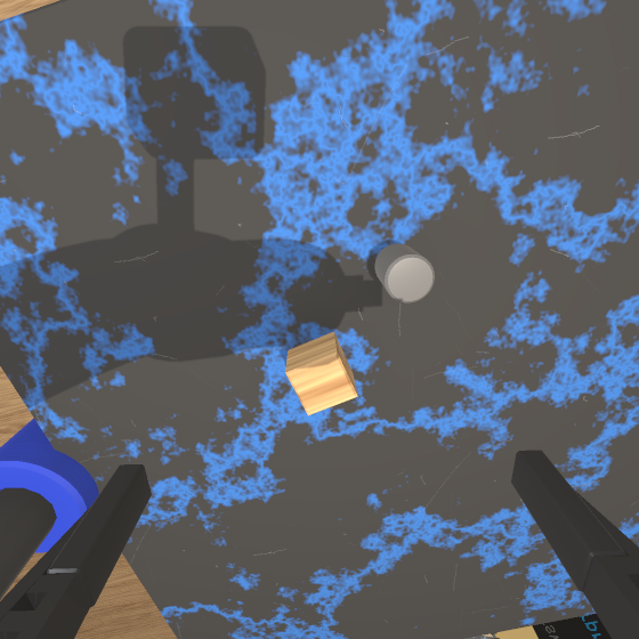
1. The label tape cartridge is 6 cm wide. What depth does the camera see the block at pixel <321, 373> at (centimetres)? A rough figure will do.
The distance between the lens and the block at pixel <321, 373> is 23 cm.
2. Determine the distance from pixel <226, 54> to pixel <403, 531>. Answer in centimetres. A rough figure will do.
Measured point to point, pixel <226, 54> and pixel <403, 531> are 36 cm apart.
